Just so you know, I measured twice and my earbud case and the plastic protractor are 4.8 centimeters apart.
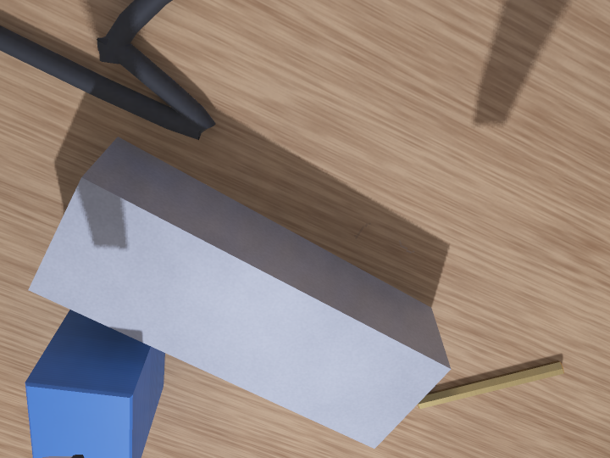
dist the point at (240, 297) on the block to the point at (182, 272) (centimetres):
1.5
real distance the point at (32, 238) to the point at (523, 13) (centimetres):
14.5
